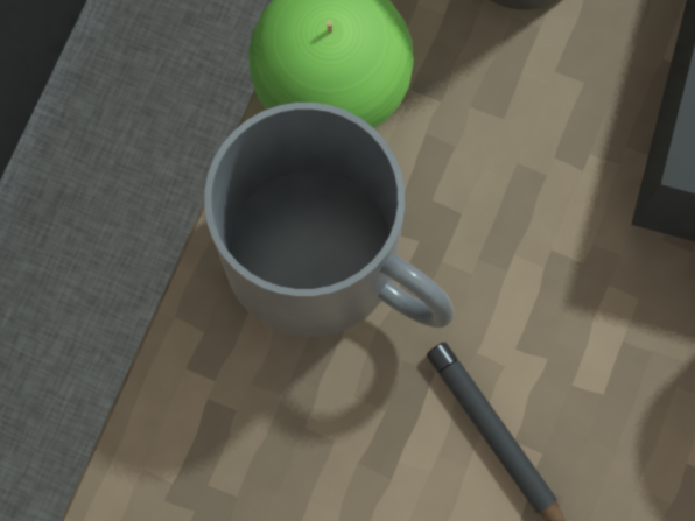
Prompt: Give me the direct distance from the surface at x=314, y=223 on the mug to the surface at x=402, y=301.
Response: 6.7 cm

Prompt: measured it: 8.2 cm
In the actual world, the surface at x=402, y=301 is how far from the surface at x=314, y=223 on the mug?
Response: 8.2 cm

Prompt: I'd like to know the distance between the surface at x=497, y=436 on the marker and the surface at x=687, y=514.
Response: 12.1 cm

